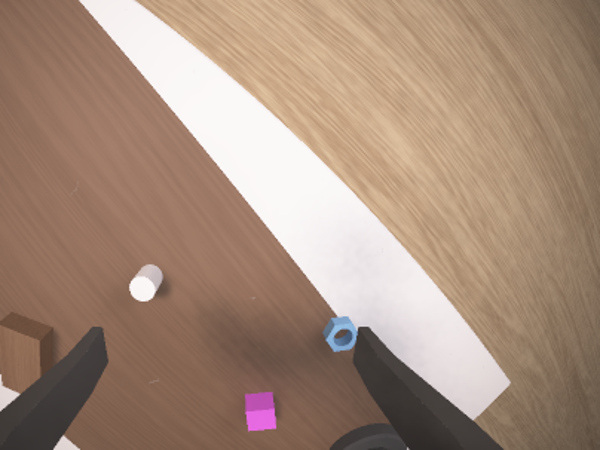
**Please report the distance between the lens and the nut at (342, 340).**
approx. 11.6 inches

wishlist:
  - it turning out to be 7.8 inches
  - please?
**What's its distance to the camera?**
approx. 11.6 inches

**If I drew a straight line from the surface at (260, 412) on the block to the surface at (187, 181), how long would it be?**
approx. 8 inches

